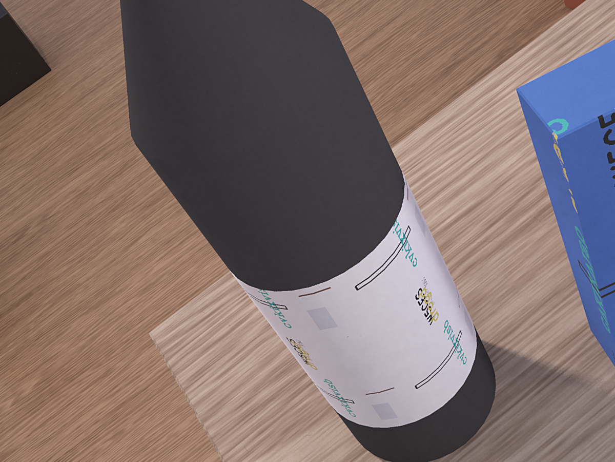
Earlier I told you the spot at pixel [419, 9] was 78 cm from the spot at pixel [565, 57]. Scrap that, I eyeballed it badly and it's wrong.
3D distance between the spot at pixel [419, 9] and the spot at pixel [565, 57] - 140.1 cm
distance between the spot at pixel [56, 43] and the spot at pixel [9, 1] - 58.3 cm
